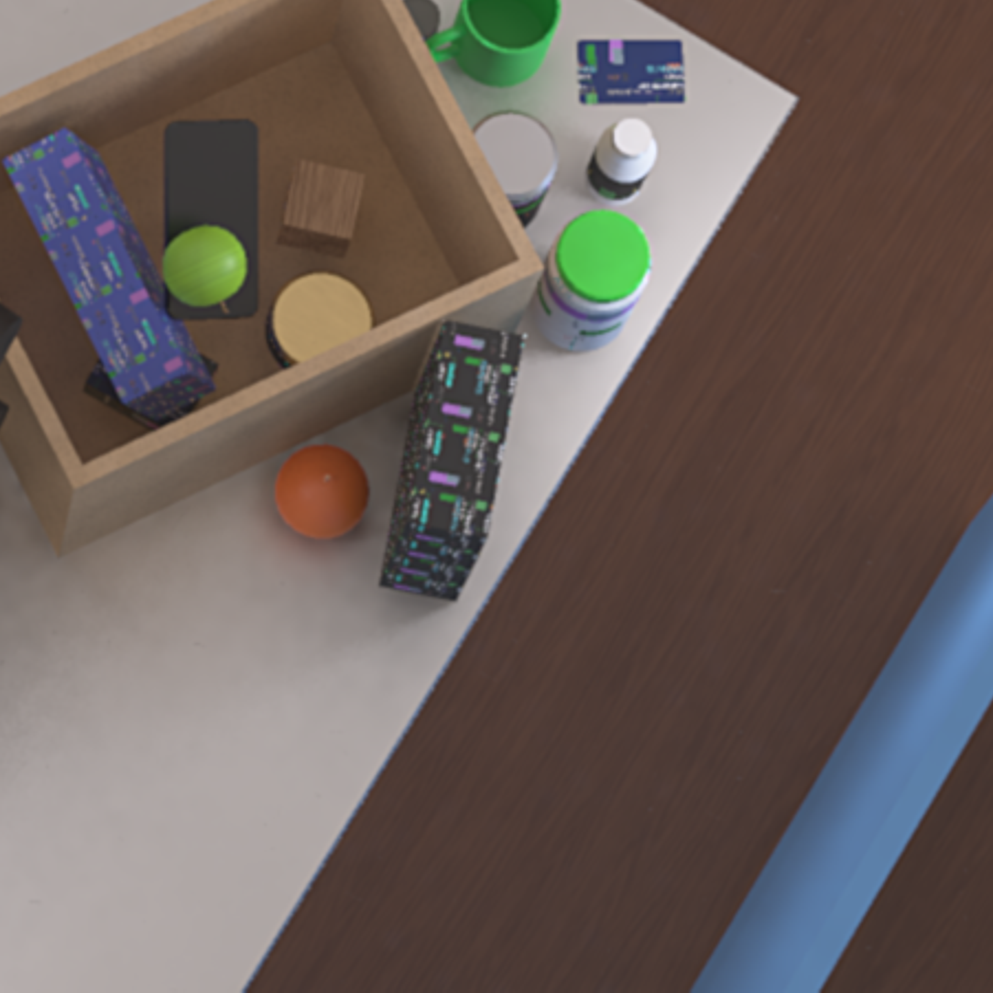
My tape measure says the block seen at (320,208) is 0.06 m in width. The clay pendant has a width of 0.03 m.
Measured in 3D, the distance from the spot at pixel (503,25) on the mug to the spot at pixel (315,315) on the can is 0.34 m.
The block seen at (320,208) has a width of 0.06 m.
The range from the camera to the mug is 5.71 m.
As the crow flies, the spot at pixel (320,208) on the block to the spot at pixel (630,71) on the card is 0.33 m.
